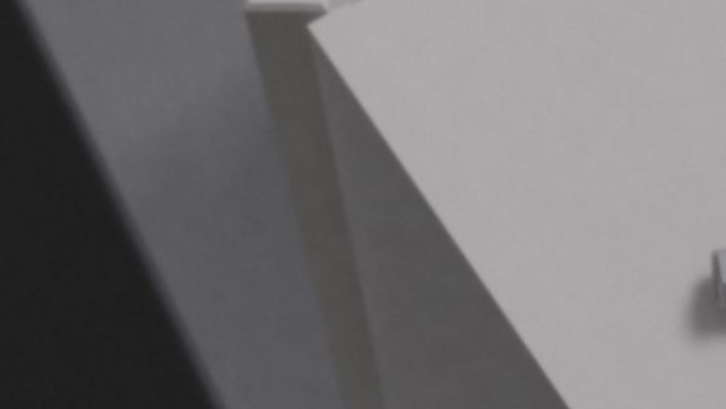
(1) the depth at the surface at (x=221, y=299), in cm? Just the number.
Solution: 70.1
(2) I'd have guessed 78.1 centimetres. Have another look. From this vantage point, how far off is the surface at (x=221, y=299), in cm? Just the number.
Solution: 70.1
